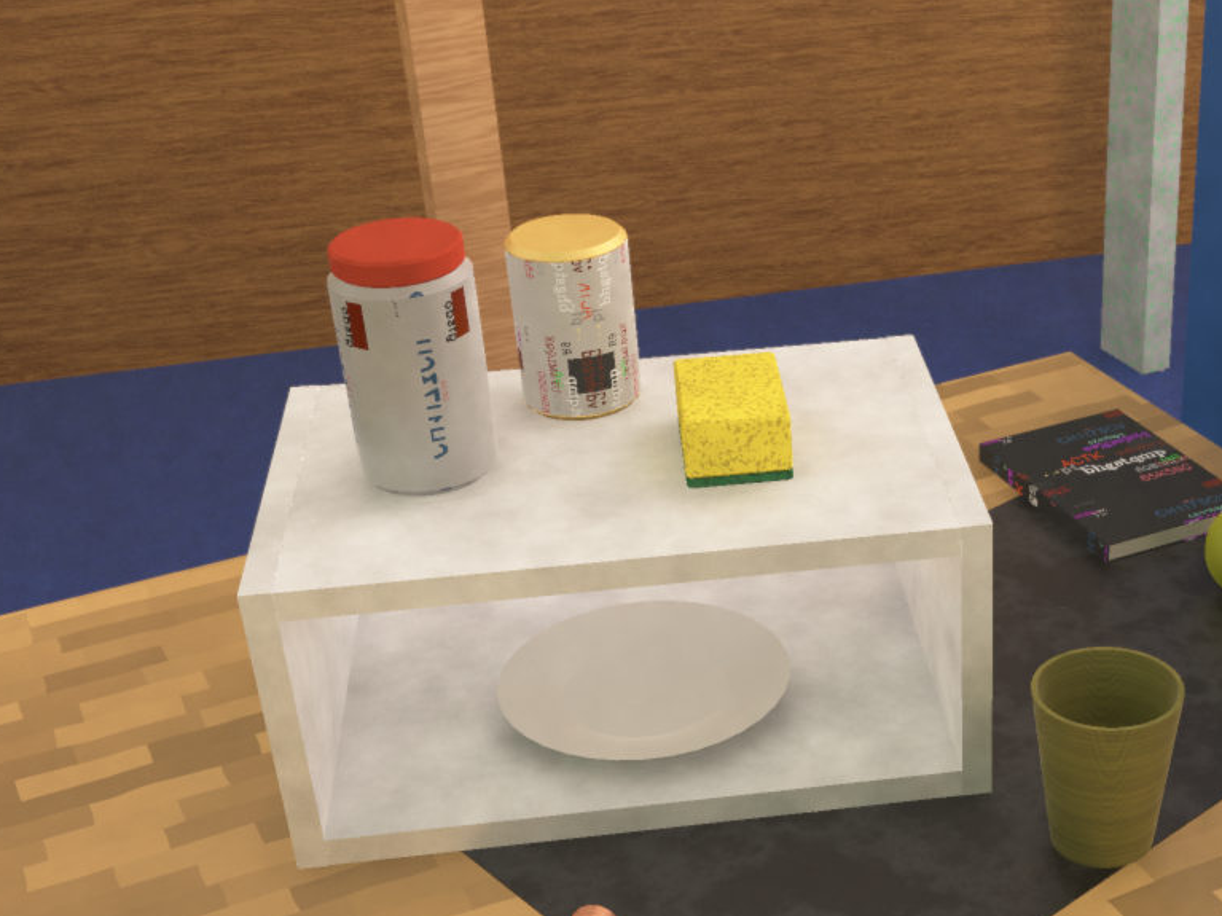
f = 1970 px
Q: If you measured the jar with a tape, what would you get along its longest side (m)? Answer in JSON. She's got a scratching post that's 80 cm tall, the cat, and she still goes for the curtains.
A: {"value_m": 0.156}
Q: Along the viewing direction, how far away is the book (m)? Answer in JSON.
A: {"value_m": 1.489}
